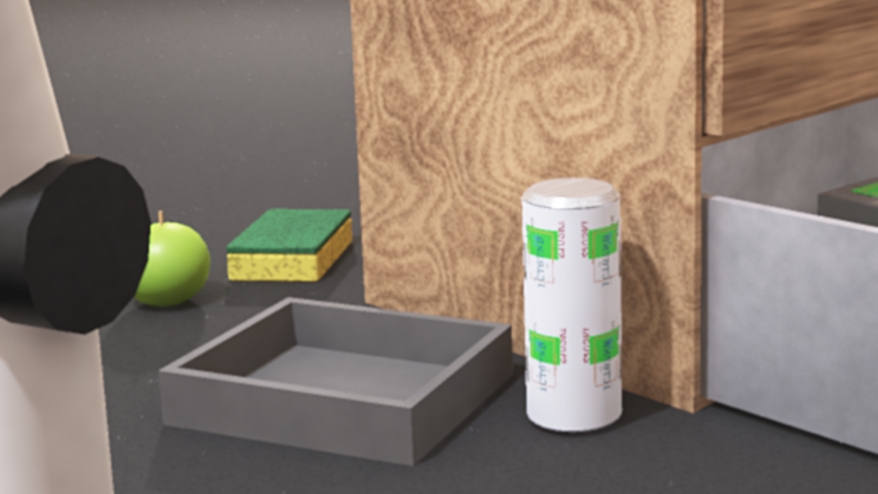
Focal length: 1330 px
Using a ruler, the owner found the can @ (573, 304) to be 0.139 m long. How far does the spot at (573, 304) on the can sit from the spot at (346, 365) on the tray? approximately 0.19 m
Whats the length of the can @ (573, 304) 0.139 m
